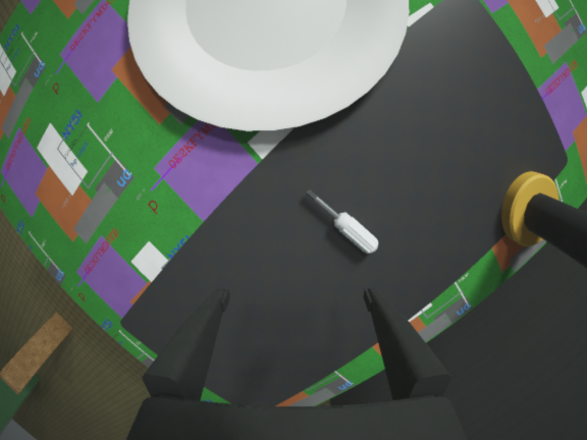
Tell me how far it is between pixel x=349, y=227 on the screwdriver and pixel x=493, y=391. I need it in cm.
50.6 centimetres
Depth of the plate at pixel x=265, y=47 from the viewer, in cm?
23.5 centimetres
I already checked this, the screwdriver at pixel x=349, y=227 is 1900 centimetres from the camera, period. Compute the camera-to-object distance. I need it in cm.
About 27.5 centimetres, going by the photo. Is 1900 centimetres a typo?
